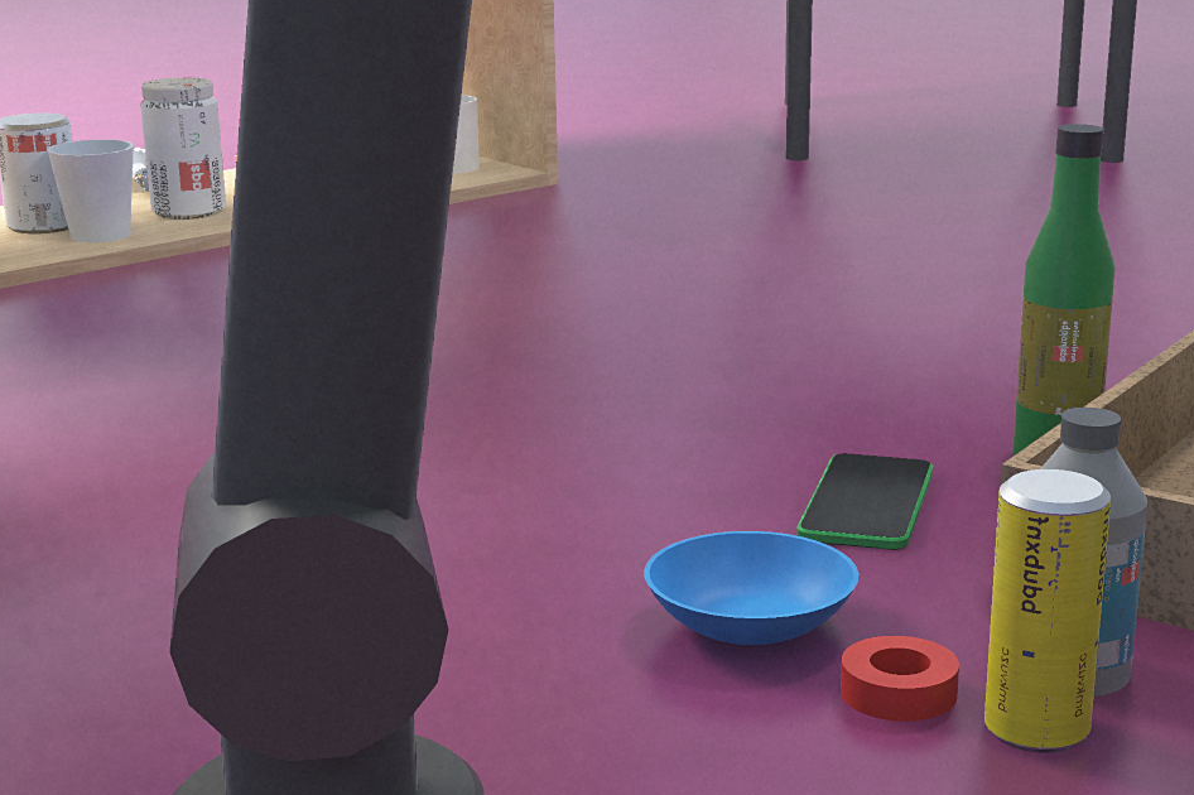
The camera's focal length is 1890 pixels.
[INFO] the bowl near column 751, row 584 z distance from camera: 43.8 in
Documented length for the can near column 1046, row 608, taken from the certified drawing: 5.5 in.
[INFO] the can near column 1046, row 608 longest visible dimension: 5.5 in
